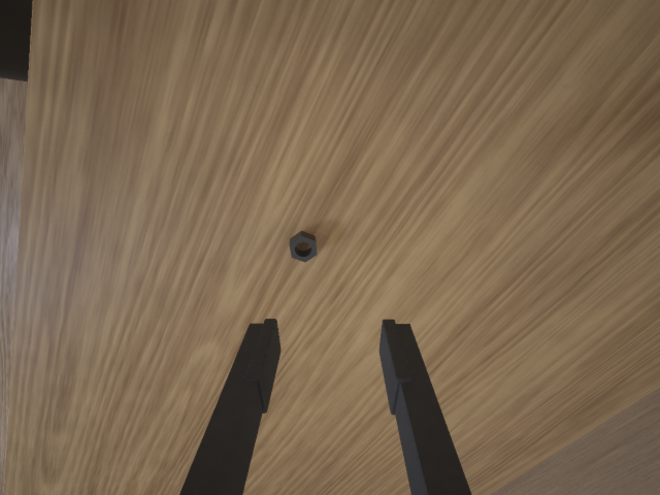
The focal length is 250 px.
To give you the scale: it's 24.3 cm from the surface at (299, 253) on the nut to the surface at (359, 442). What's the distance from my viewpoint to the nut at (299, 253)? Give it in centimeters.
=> 16.1 cm
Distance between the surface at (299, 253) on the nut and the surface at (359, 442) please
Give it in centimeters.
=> 24.3 cm
